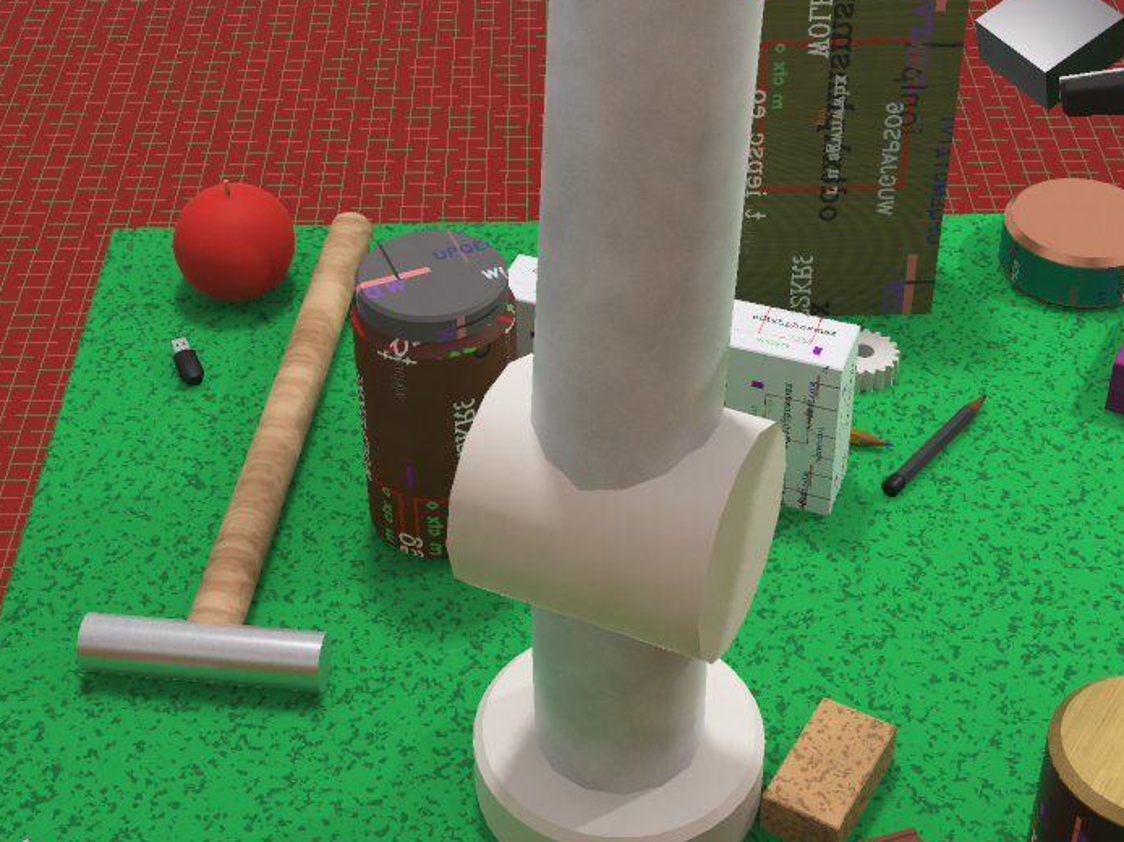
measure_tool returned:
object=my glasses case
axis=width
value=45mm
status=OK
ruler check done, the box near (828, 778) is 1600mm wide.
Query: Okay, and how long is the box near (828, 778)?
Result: It comes to about 63mm.
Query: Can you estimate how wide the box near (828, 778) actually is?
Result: It looks closer to 38mm, so I'd double-check that 1600mm.
